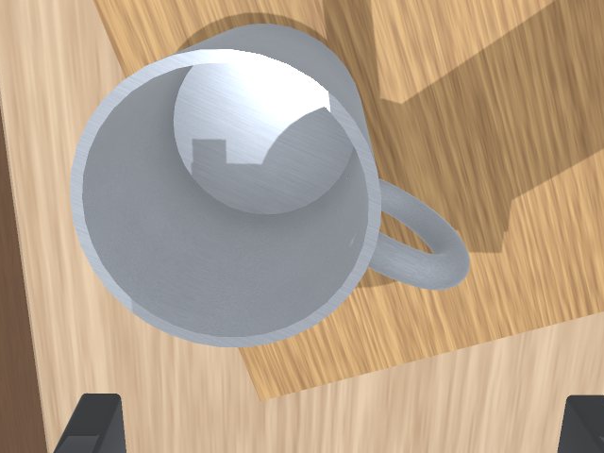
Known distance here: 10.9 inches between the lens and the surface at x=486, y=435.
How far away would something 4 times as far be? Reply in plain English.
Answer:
Going by the figure you gave, it's 43.6 inches.
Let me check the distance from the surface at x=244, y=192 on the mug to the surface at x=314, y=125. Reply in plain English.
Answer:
1.4 inches
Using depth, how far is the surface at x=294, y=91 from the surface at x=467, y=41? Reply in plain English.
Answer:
It comes to 2.4 inches.
